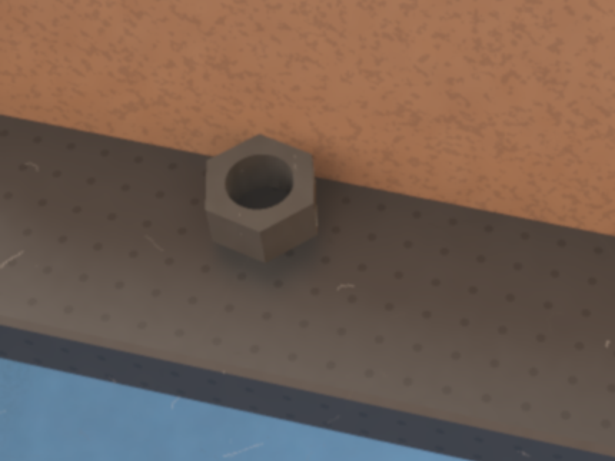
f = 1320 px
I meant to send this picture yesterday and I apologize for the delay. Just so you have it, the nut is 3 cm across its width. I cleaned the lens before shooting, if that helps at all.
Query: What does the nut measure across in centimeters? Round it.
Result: 3 cm
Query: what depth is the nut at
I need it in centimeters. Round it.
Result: 38 cm
